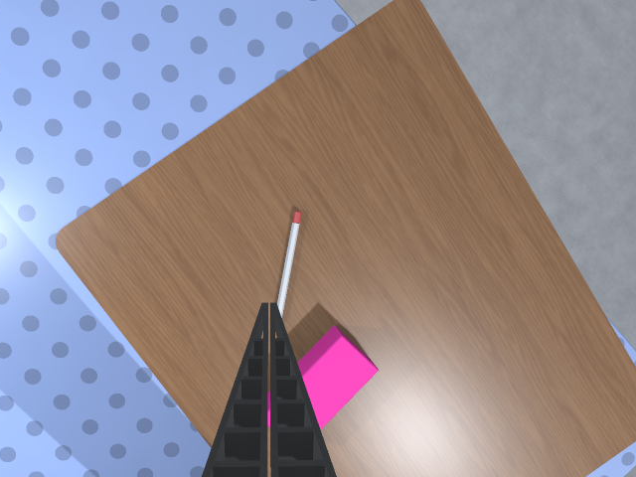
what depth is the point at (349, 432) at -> 488 millimetres
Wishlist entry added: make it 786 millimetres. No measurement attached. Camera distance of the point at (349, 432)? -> 488 millimetres
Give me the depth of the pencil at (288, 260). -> 449 millimetres
